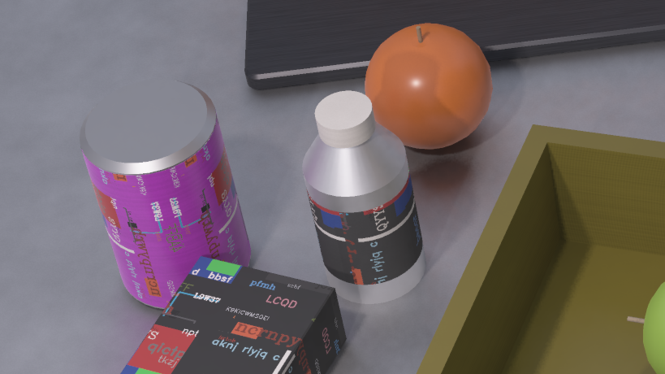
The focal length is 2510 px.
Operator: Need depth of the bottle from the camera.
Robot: 4.3 ft
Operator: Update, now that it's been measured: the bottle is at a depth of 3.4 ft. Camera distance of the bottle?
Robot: 3.4 ft
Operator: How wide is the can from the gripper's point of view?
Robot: 0.2 ft
